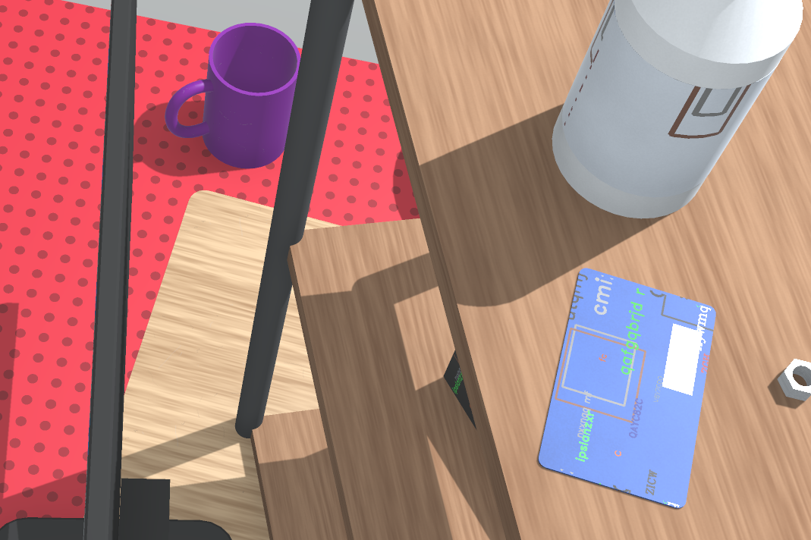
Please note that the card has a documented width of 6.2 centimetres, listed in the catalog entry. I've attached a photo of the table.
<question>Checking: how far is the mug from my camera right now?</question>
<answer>128.2 centimetres</answer>
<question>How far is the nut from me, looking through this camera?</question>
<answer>60.6 centimetres</answer>
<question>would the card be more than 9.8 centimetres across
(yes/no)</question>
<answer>no</answer>
